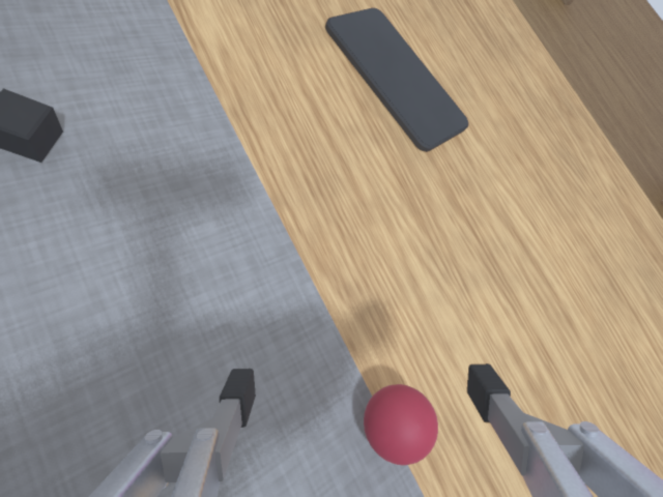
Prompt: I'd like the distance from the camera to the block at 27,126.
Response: 18.6 cm

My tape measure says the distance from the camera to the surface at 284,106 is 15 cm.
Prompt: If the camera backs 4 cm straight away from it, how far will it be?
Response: 19 cm

